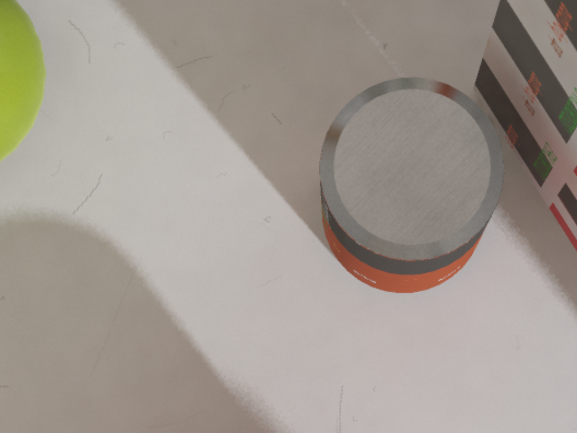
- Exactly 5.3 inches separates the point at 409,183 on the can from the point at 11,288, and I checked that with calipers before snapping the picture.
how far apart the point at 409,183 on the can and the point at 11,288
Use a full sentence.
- A string stretched from the point at 409,183 on the can to the point at 11,288 would measure 5.3 inches.
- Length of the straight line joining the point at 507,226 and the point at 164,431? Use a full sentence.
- The point at 507,226 and the point at 164,431 are 3.7 inches apart.
